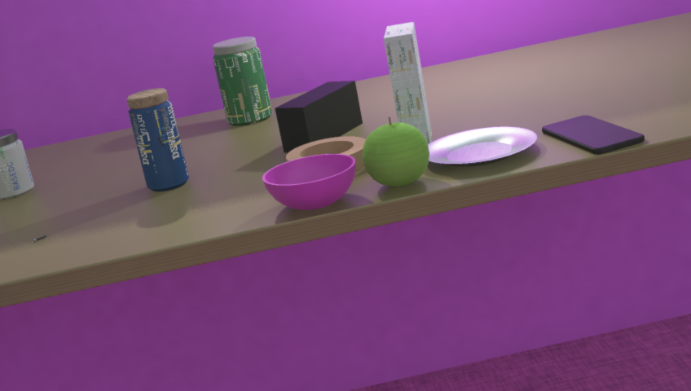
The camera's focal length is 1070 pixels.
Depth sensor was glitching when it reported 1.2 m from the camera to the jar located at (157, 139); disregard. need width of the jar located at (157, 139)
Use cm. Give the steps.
Distance: about 149.5 cm
Opposite edges: (136, 145), (179, 134)
Apparent size = sqrt((179 - 136)^2 + (145 - 134)^2) = 44 px
True size = distance * apparent size / focal length = 149.5 * 44 / 1070 = 6.1 cm
